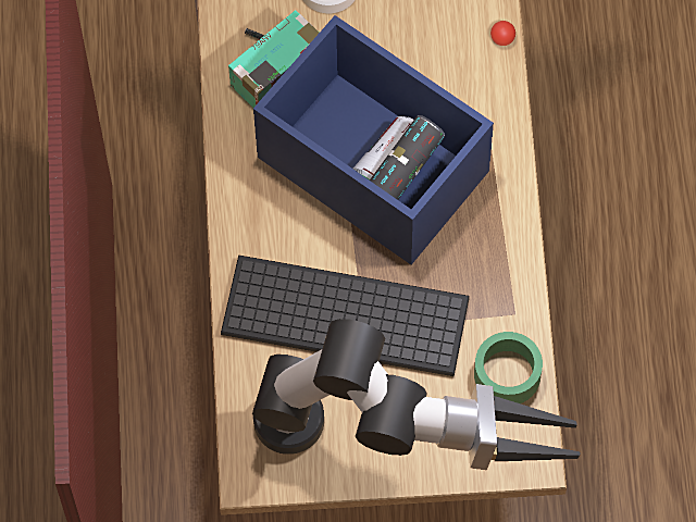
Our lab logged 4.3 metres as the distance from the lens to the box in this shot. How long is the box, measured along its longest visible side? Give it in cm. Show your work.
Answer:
Depth: about 430.0 cm (as stated)
Opposite edges: (237, 90), (305, 18)
Span in pixels = sqrt((305 - 237)^2 + (90 - 18)^2) = 99 px
Focal length: about 2860 px
Actual span = depth * span in pixels / focal length = 430.0 * 99 / 2860 = 14.9 cm
